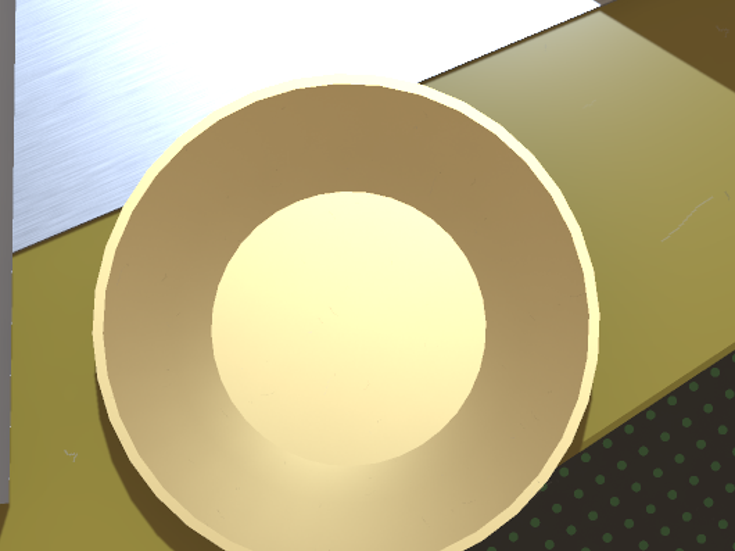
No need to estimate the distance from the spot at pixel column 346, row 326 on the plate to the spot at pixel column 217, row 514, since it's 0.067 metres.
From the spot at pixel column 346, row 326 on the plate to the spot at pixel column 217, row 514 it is 0.067 metres.
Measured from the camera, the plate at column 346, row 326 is 0.606 metres away.
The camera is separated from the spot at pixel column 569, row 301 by 0.589 metres.
